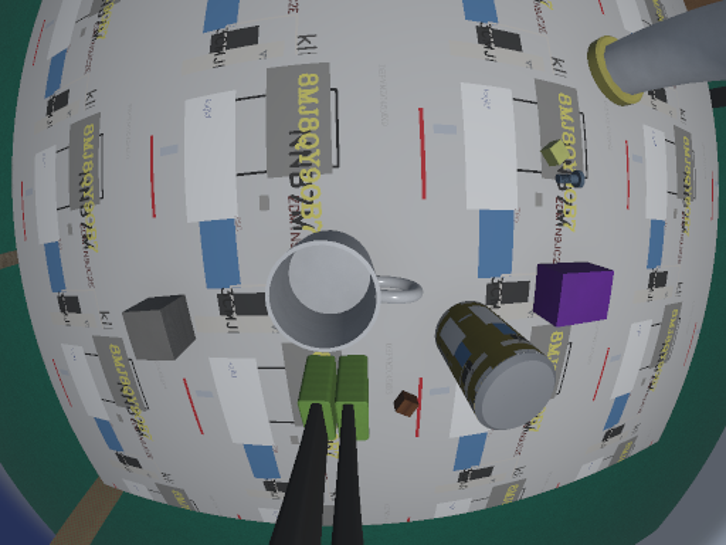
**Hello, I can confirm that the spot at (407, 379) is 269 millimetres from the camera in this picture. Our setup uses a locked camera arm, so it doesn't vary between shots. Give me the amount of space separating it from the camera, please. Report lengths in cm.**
26.9

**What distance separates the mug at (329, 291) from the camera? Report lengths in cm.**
24.5

